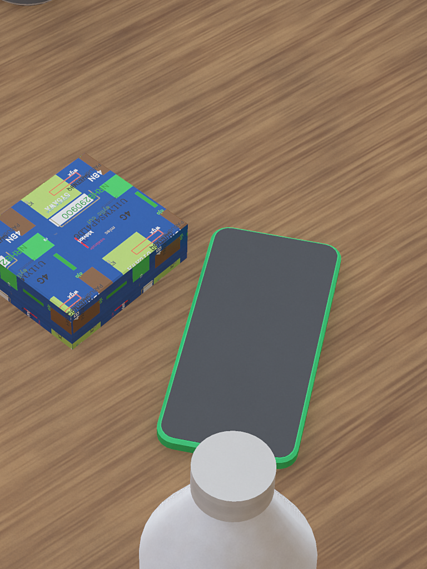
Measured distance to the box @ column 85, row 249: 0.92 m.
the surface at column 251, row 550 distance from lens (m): 0.66
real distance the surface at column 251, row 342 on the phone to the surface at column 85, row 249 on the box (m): 0.09
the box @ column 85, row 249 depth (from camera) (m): 0.92
